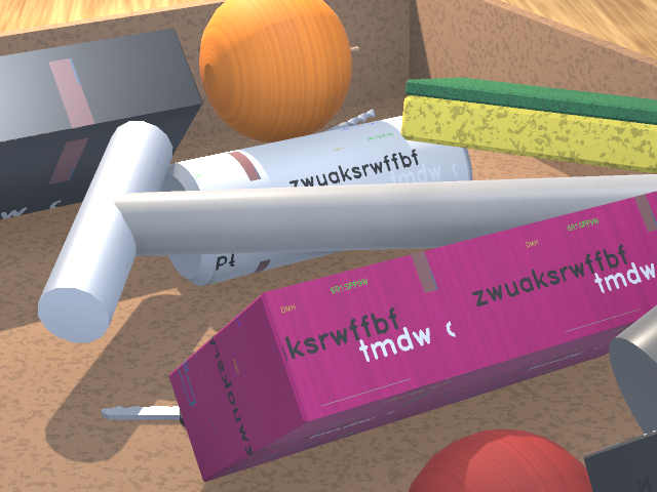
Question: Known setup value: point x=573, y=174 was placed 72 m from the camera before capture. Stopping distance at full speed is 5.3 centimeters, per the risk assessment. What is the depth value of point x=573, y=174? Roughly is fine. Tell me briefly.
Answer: It looks closer to 72 centimeters, so I'd double-check that 72 m.

